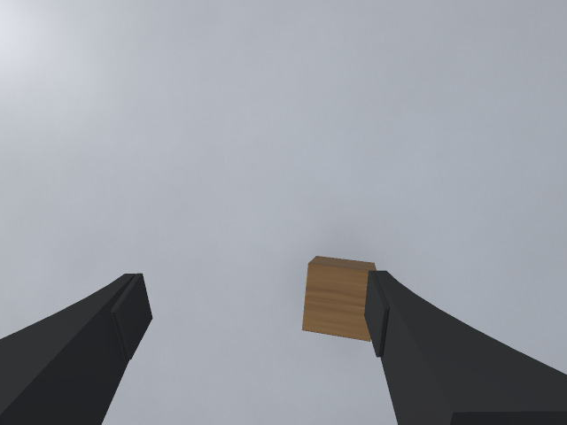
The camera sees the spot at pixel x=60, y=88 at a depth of 20.6 cm.
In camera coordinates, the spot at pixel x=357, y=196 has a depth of 16.8 cm.
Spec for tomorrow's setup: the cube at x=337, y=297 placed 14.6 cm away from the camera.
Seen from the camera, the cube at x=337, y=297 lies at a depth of 14.1 cm.
